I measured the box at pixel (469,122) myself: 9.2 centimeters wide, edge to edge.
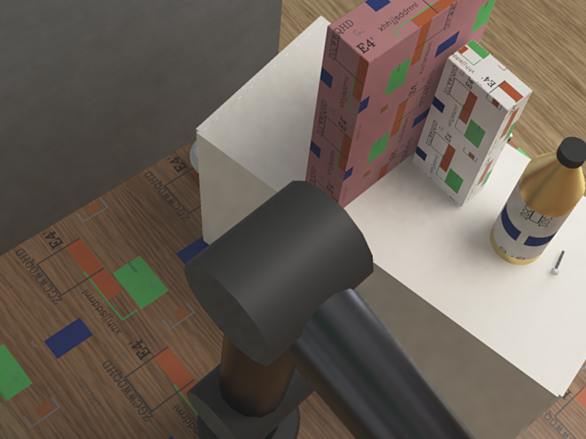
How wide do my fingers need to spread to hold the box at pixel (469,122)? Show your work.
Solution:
True size = 9.2 cm (your figure)
So the width is 9.2 cm.
